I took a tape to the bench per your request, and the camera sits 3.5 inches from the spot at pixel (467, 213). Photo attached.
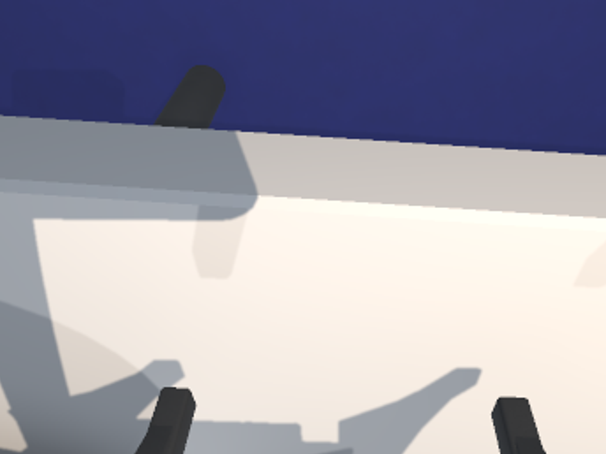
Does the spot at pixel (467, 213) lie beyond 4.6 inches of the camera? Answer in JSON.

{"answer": false}

